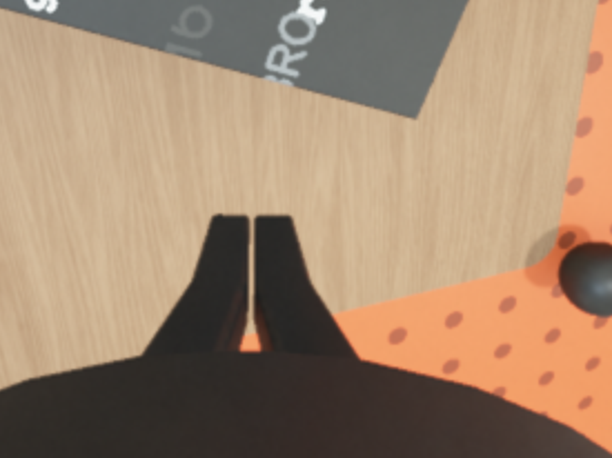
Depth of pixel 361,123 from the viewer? 295 millimeters
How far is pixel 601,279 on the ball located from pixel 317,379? 358 millimeters
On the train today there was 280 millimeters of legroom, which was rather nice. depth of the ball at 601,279 360 millimeters
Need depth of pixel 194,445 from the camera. 33 millimeters
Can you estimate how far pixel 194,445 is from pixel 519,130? 327 millimeters
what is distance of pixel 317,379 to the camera 38 millimeters
